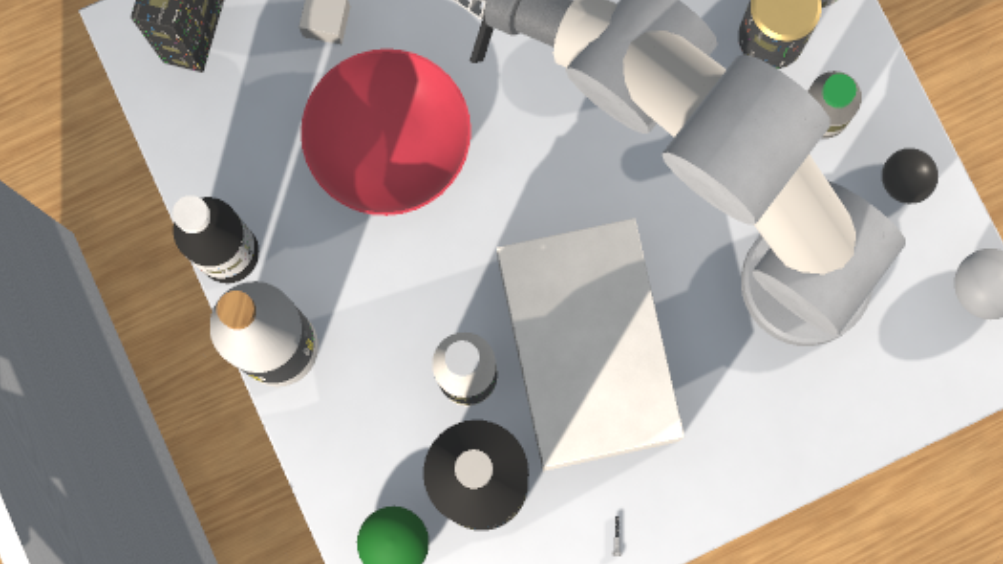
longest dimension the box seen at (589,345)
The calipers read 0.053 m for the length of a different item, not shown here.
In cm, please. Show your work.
Depth ≈ 190.2 cm
Endpoints: (566, 234), (613, 453)
Size in pixels = sqrt((613 - 566)^2 + (453 - 234)^2) = 224 px
Focal length ≈ 2080 px
Actual size = depth * size in pixels / focal length = 190.2 * 224 / 2080 = 20.5 cm
